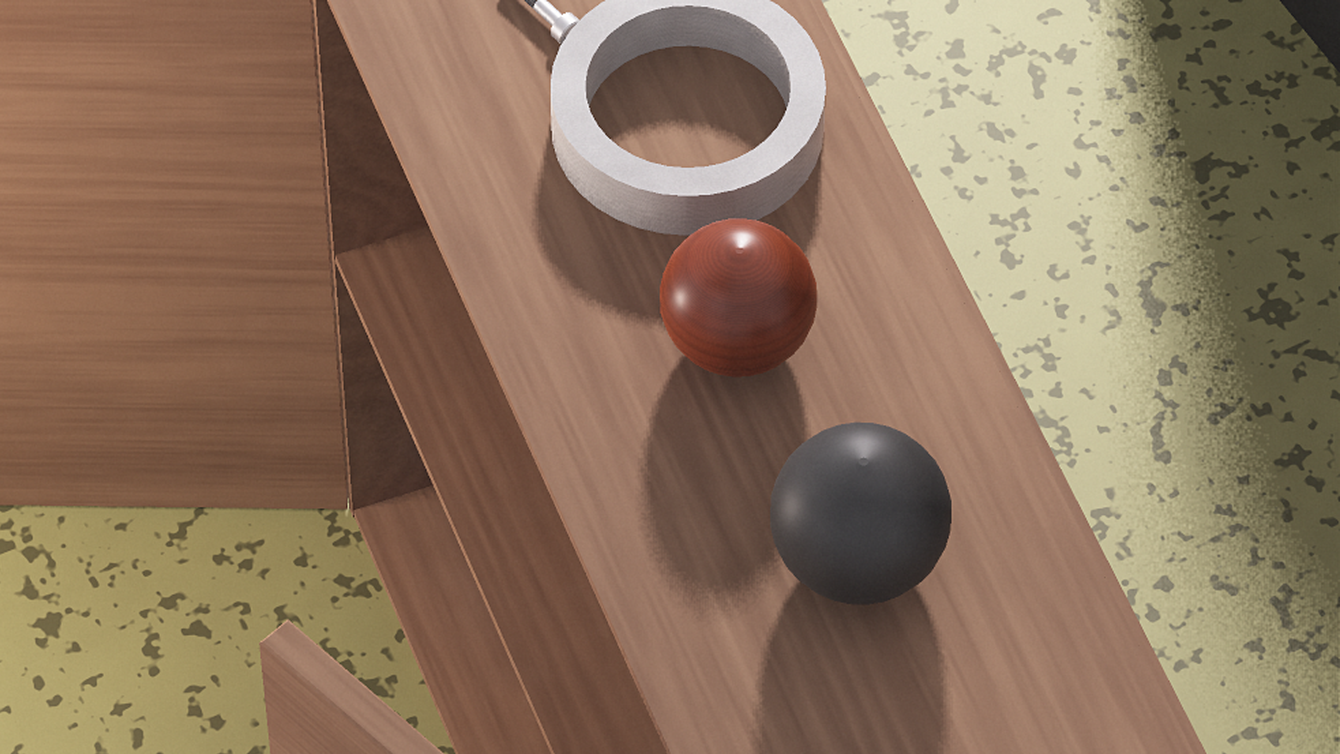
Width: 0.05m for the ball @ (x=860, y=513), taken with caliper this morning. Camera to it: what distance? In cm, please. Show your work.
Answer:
Physical span ≈ 5.0 cm (from the question)
Edge pixels: (770, 514), (950, 514)
Span in the image = 950 − 770 = 180 px
Focal length ≈ 5880 px
Depth = focal length × physical span ÷ span in the image = 5880 × 5.0 ÷ 180 = 163.3 cm
